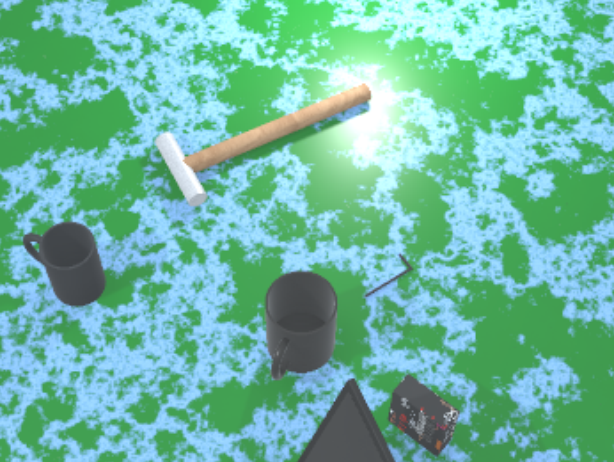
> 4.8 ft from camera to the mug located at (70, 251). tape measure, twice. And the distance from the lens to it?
4.8 ft.
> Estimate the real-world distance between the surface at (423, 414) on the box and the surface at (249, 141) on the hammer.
1.6 ft.
